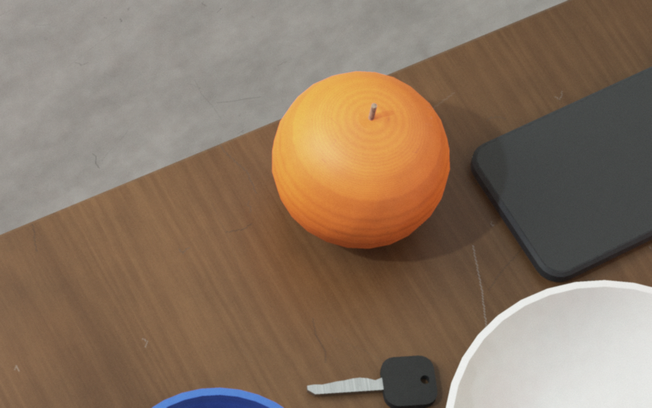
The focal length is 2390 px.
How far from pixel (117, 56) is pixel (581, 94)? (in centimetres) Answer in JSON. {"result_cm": 44}
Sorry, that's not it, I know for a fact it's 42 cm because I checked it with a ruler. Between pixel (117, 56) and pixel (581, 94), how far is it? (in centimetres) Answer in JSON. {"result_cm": 42}
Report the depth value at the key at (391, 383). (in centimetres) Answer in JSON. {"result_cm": 98}
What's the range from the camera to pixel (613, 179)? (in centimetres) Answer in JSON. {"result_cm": 103}
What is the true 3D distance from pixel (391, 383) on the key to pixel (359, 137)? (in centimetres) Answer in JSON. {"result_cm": 10}
